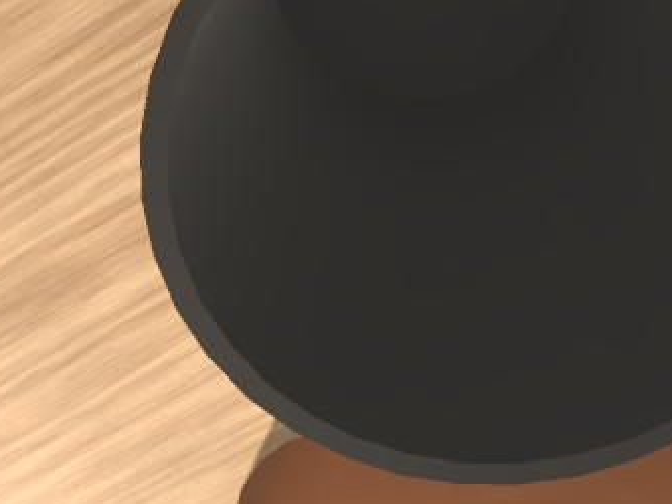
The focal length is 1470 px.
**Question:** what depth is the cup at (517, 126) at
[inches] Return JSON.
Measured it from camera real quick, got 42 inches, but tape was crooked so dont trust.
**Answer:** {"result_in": 9.2}

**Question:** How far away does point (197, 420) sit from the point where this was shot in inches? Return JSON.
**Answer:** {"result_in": 11}

